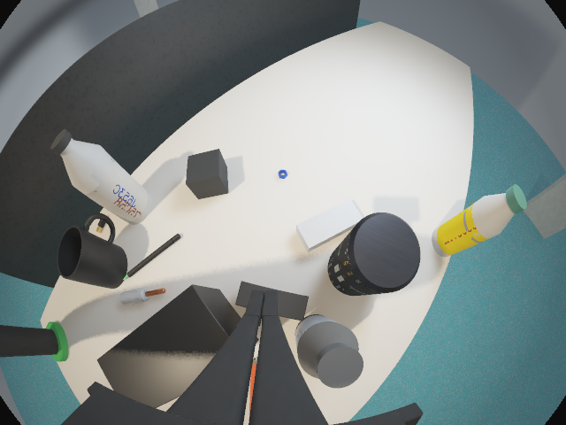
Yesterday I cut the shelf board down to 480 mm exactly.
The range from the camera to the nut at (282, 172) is 325 mm.
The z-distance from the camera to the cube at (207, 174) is 271 mm.
